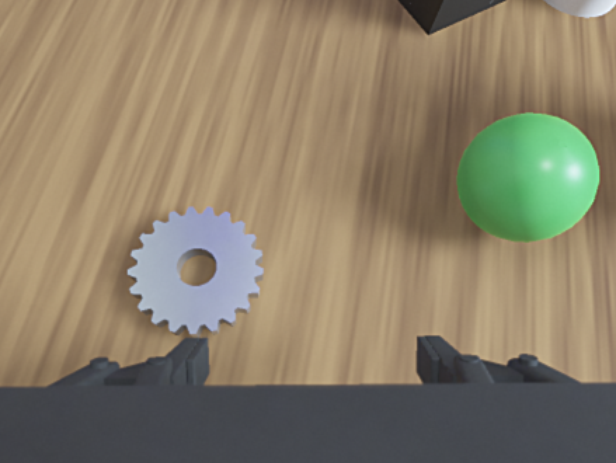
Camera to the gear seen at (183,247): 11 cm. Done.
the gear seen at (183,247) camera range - 11 cm
